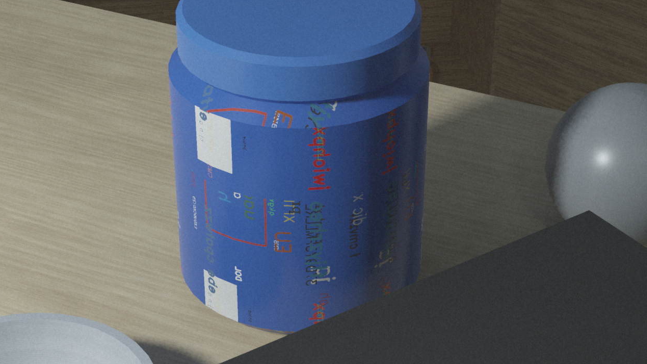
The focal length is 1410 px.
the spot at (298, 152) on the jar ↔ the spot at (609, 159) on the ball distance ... 112 mm.
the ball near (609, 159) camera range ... 454 mm.
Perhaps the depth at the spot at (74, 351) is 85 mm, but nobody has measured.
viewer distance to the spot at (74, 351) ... 416 mm.
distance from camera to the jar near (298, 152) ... 404 mm.
